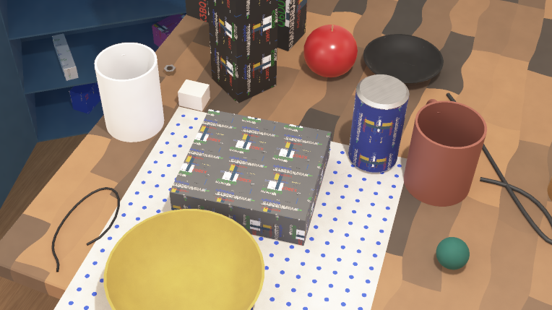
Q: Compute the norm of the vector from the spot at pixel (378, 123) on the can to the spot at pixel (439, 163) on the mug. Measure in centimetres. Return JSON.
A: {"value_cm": 8.9}
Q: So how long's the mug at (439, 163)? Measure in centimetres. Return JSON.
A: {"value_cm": 13.4}
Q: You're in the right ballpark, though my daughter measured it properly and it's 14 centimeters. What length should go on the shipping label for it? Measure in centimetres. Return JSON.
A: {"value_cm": 14}
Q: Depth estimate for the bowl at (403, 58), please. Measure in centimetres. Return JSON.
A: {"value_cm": 121.4}
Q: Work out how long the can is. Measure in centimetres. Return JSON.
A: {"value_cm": 13.8}
